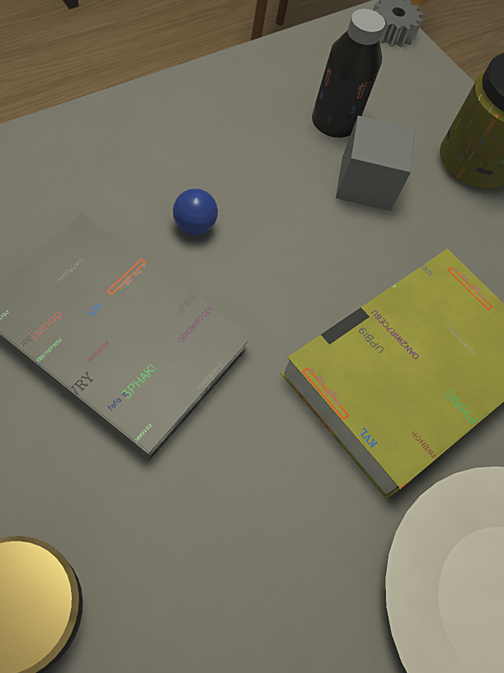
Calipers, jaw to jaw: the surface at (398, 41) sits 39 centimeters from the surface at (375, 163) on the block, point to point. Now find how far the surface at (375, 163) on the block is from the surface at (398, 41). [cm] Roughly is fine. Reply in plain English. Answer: The Euclidean distance from the surface at (375, 163) on the block to the surface at (398, 41) measures 39 centimeters.
